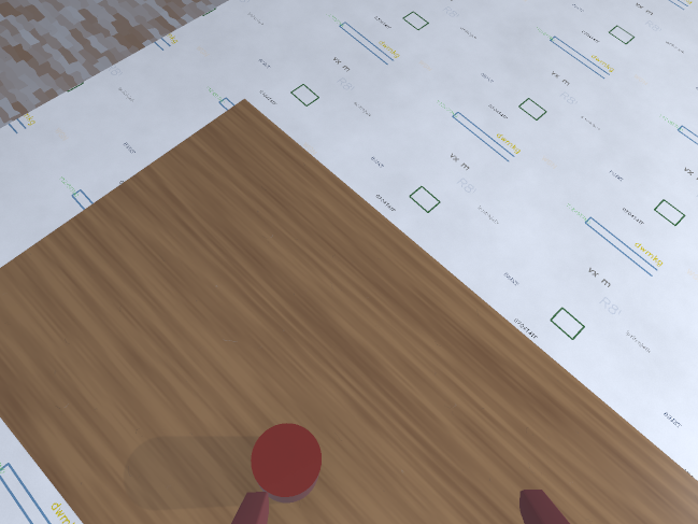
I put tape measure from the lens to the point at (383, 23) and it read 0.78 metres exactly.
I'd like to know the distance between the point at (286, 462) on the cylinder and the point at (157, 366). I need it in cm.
17.1
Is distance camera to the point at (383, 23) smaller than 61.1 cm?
no
